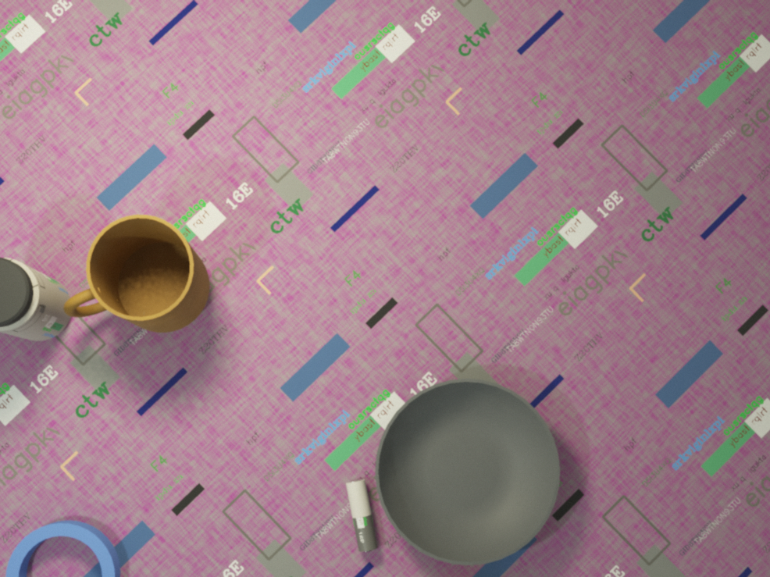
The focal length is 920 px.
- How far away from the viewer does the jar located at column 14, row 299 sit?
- It's about 0.756 meters away.
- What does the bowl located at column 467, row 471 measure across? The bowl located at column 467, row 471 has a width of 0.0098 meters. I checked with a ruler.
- It looks closer to 0.169 meters, so I'd double-check that 0.0098 meters.
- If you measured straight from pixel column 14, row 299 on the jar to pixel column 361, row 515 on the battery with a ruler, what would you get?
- It's about 0.362 meters.
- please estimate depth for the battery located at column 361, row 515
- It's 0.86 meters away.
